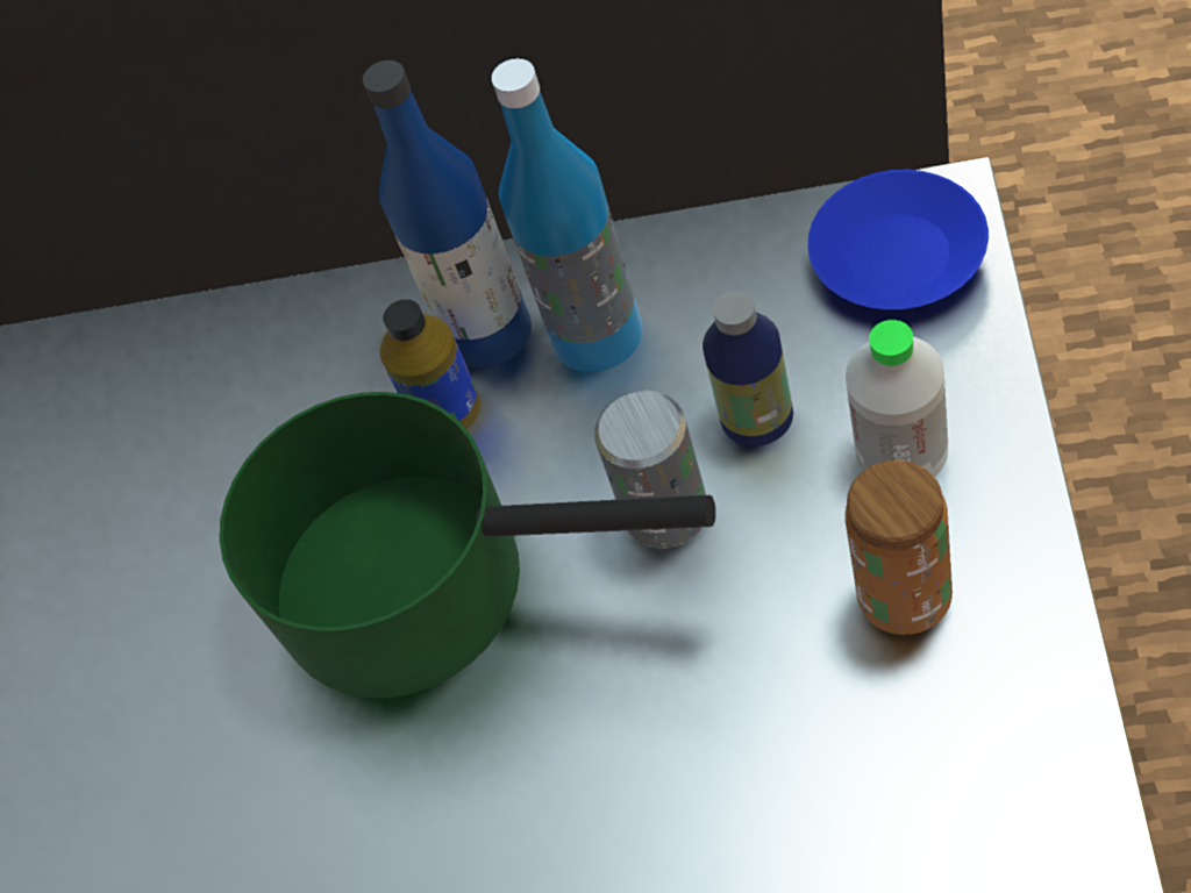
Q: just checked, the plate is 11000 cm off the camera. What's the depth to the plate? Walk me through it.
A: 11000 cm can't be right, so I'll go by the picture.
Real size ≈ 14.2 cm
Edges: (808, 239), (988, 239)
Size in the image = 988 - 808 = 180 px
Focal length ≈ 1800 px
Depth = focal length · real size / size in the image = 1800 · 14.2 / 180 = 142.0 cm
